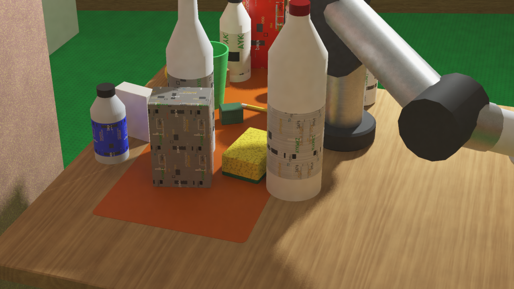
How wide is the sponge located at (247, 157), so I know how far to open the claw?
7.2 cm
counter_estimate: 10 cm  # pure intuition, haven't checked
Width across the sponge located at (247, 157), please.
7.2 cm
